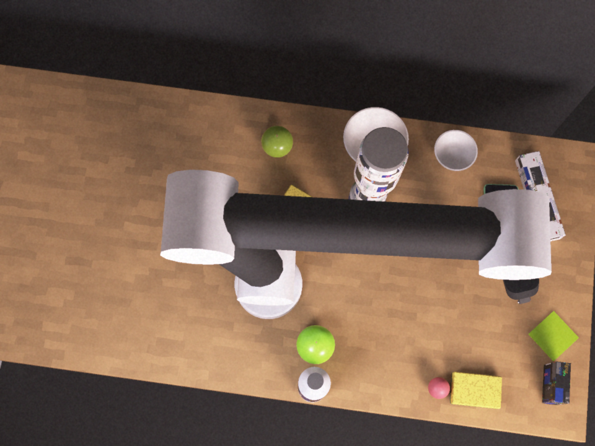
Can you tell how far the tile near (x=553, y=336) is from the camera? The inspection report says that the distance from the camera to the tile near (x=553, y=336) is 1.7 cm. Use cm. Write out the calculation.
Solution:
1.7 cm can't be right, so I'll go by the picture.
Actual size: about 7.3 cm
Edge pixels: (540, 347), (566, 324)
Apparent size = sqrt((566 - 540)^2 + (347 - 324)^2) = 35 px
Focal length: about 840 px
Distance from the camera = focal length * actual size / apparent size = 840 * 7.3 / 35 = 175.2 cm
